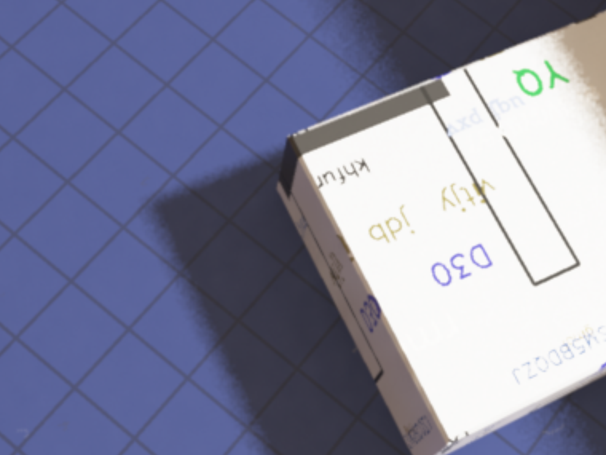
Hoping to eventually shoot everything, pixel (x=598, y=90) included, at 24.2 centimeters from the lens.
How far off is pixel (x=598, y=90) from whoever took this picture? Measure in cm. Maybe 22.4 centimeters.
